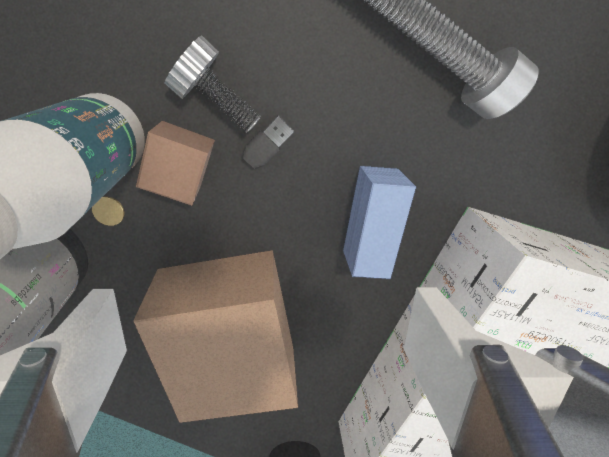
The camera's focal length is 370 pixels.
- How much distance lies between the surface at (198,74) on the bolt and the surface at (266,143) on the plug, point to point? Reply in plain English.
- Straight-line distance, the surface at (198,74) on the bolt to the surface at (266,143) on the plug: 2 inches.
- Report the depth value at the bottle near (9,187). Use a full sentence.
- Relative to the camera, the bottle near (9,187) sits at a depth of 4.2 inches.
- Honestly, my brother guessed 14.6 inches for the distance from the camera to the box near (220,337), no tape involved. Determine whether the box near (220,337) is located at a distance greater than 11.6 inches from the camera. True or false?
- false
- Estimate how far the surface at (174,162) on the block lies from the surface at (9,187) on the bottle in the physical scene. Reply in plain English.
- Straight-line distance, the surface at (9,187) on the bottle to the surface at (174,162) on the block: 3.2 inches.
